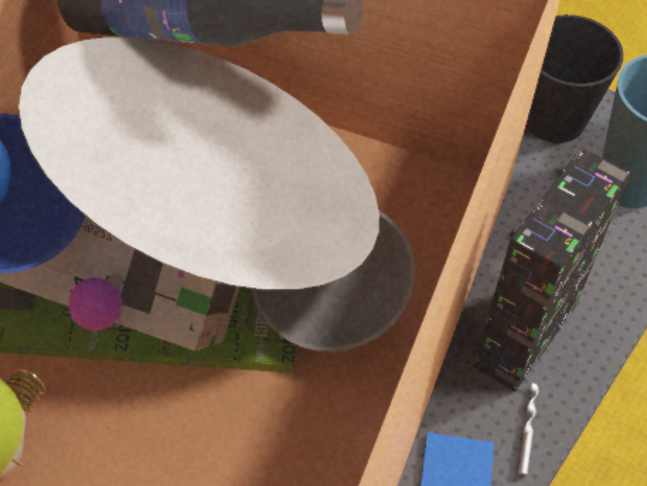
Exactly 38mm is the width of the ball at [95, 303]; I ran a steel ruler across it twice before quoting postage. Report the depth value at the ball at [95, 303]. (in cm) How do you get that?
Real size = 3.8 cm (as stated)
Endpoints: (68, 303), (121, 303)
Size in the image = 121 - 68 = 53 px
Focal length ≈ 1190 px
Depth = focal length × real size / size in the image = 1190 × 3.8 / 53 = 85.3 cm
